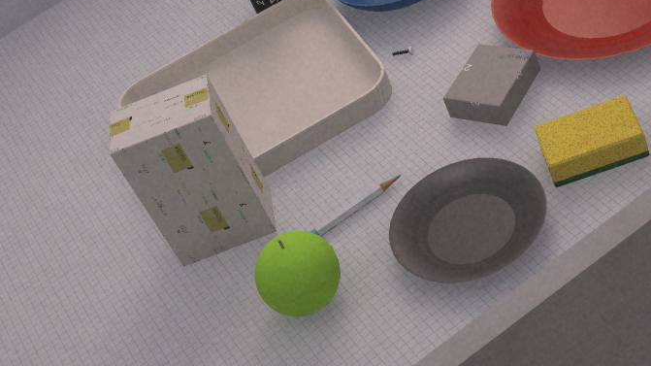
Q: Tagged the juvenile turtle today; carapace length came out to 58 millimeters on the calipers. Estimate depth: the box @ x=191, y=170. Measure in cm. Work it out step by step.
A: Physical size ≈ 17.2 cm
Opposite edges: (148, 97), (231, 247)
Size in the image = sqrt((231 - 148)^2 + (247 - 97)^2) = 171 px
Focal length ≈ 1240 px
Distance from the camera = focal length * physical size / size in the image = 1240 * 17.2 / 171 = 124.7 cm
